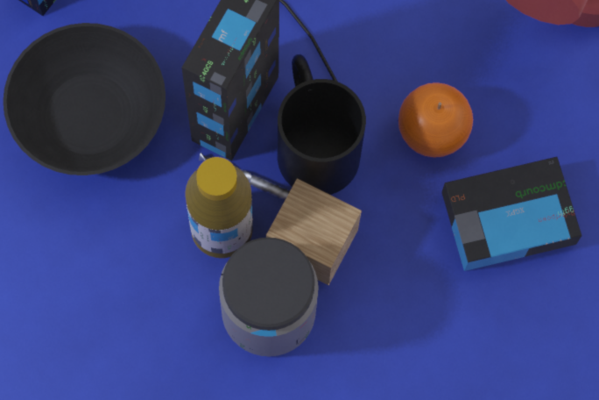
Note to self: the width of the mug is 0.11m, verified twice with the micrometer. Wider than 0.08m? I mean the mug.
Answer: yes
